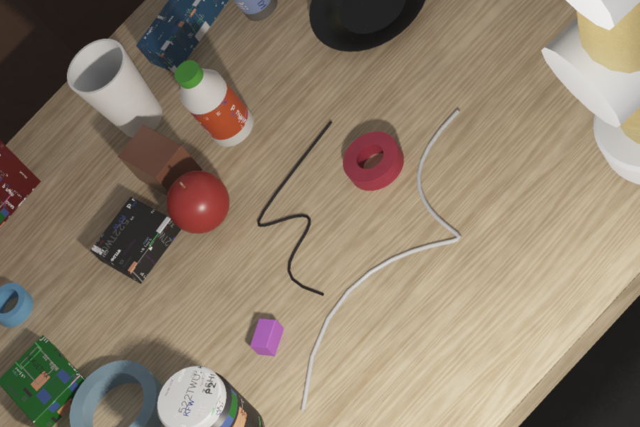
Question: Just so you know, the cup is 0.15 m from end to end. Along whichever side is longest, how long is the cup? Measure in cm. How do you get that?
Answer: True span ≈ 15.0 cm (your figure)
So the length is 15.0 cm.
